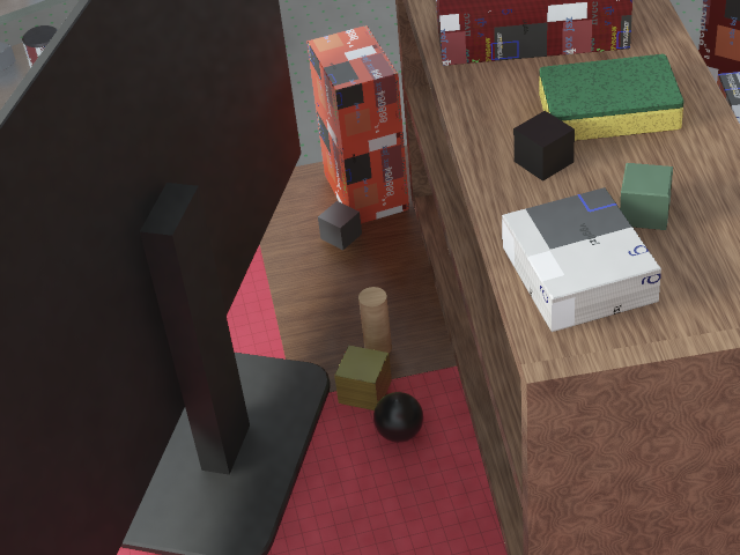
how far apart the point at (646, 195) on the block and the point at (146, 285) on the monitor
They're about 0.365 m apart.
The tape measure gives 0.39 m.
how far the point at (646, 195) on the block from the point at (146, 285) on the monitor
0.39 m
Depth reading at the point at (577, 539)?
The depth is 1.058 m.
